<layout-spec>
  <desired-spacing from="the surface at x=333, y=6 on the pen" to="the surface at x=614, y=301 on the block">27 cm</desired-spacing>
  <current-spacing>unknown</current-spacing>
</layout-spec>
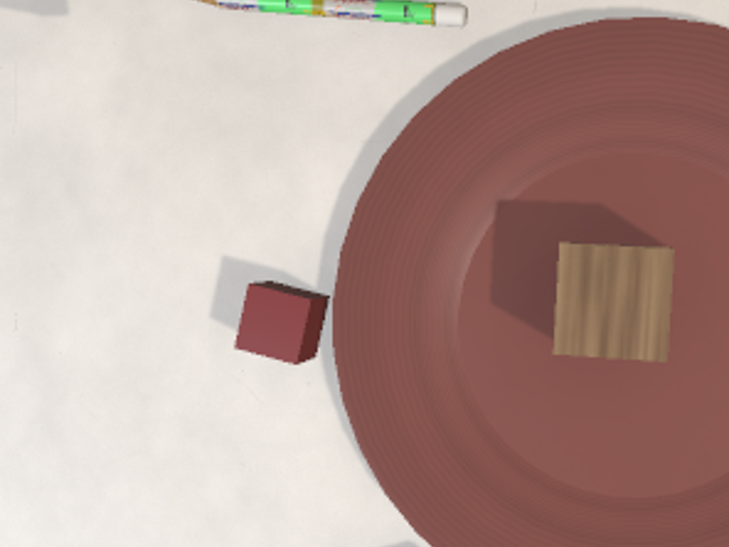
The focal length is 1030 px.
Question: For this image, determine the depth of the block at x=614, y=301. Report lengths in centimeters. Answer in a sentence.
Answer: Seen from the camera, the block at x=614, y=301 lies at a depth of 39.7cm.

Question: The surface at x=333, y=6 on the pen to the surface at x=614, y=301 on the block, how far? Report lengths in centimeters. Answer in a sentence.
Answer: The direct distance between the surface at x=333, y=6 on the pen and the surface at x=614, y=301 on the block works out to 18.2cm.

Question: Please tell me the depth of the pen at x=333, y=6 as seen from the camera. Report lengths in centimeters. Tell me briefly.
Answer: The camera depth at the pen at x=333, y=6 is 46cm.

